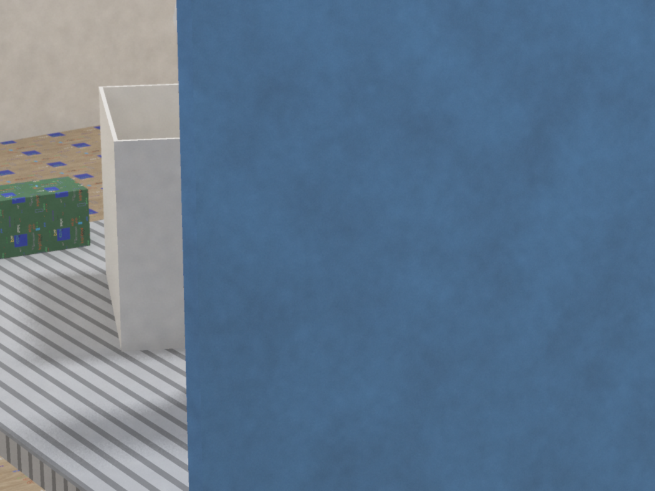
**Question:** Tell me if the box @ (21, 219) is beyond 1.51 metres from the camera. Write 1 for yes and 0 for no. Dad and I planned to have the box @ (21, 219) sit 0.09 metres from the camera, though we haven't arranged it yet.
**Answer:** 1.

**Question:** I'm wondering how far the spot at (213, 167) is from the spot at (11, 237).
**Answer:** 0.92 metres.

